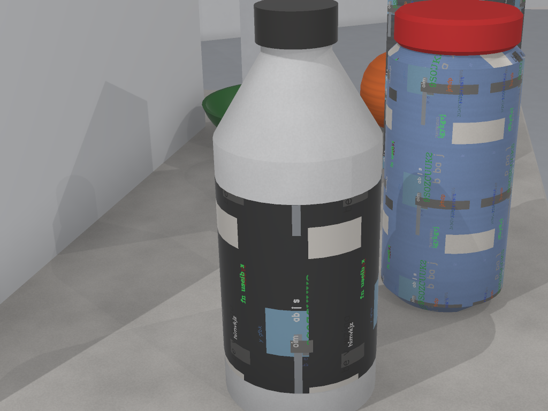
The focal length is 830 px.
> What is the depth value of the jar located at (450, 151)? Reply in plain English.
Estimated at 14.4 in.
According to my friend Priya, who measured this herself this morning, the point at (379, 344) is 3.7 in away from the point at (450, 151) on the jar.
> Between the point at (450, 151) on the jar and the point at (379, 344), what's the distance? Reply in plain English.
It's 3.7 in.
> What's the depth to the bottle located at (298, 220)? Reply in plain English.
11.5 in from the camera.
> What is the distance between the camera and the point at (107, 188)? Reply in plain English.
Depth: 20.7 in.
